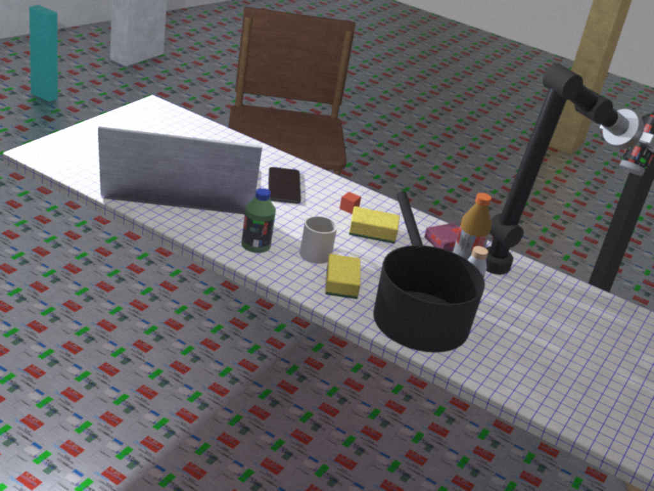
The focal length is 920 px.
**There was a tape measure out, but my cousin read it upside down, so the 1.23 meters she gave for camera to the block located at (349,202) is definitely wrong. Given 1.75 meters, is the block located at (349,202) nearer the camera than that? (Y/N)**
N

